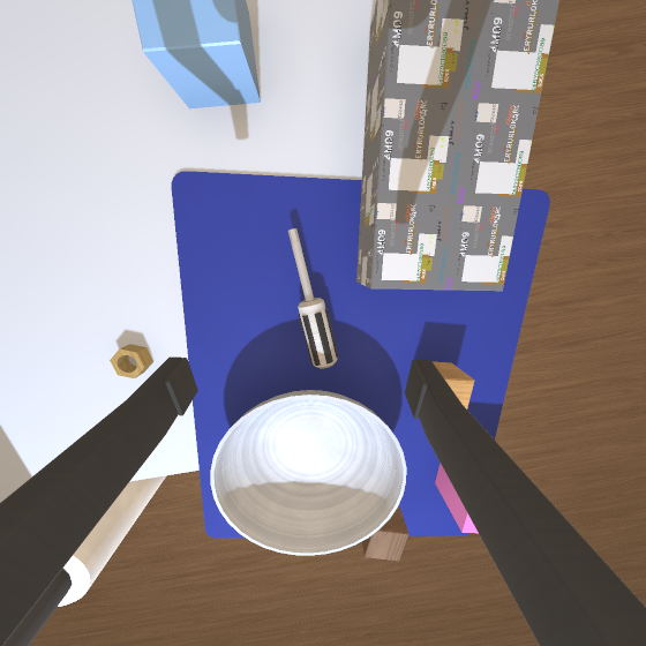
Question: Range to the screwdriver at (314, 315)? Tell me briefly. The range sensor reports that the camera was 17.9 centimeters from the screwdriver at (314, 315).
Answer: It's 17.9 centimeters.

